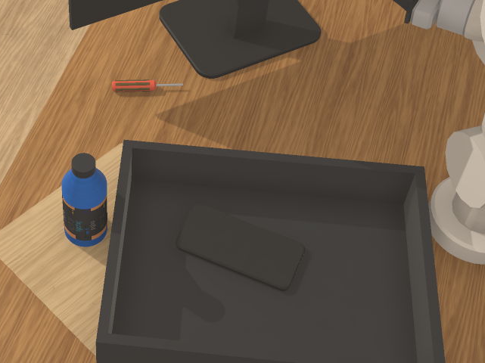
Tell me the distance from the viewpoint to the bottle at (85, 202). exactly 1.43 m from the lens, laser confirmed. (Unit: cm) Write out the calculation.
Depth = 143.0 cm, as given
So the depth is 143.0 cm.
